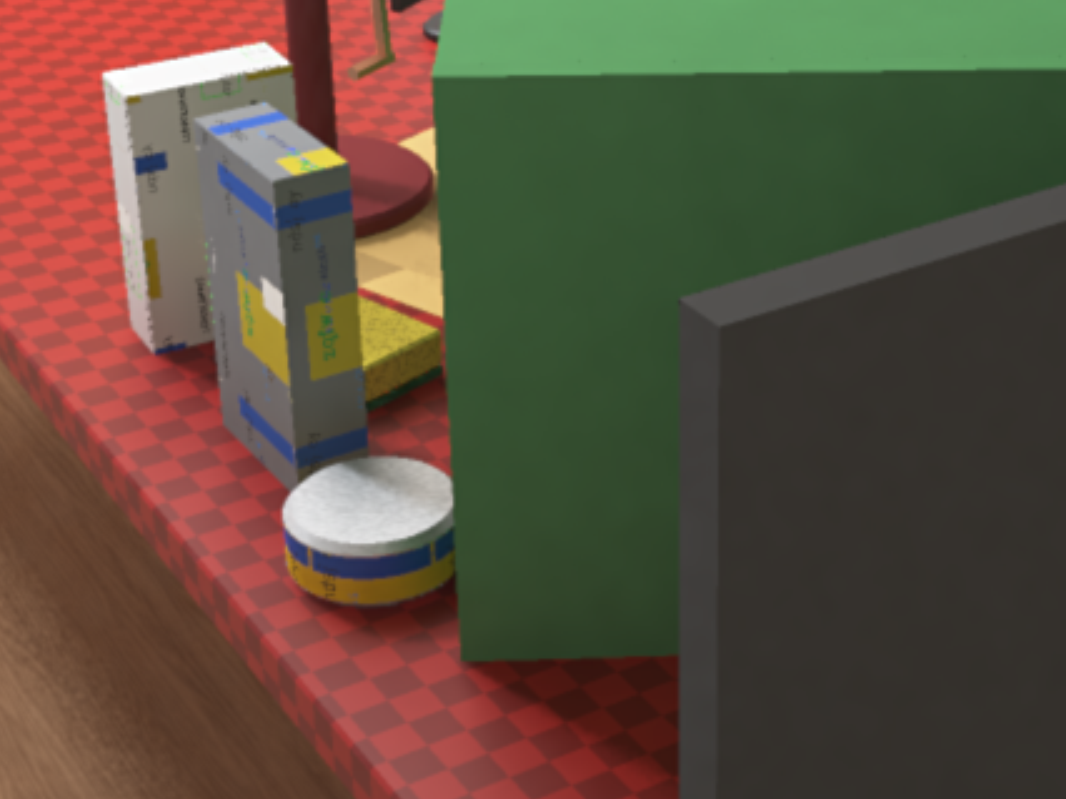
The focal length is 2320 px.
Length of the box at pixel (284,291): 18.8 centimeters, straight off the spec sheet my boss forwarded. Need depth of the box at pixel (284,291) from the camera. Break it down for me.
Real size = 18.8 cm, as given
Endpoints: (267, 103), (303, 479)
Size in pixels = sqrt((303 - 267)^2 + (479 - 103)^2) = 378 px
Distance = focal length * real size / size in pixels = 2320 * 18.8 / 378 = 115.4 cm
